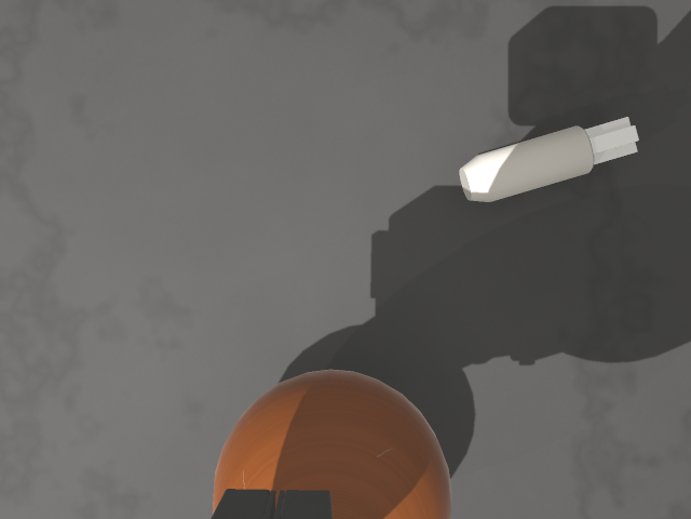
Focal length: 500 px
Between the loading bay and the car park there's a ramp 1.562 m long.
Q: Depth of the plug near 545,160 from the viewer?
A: Around 0.158 m
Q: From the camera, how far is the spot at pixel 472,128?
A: Around 0.171 m
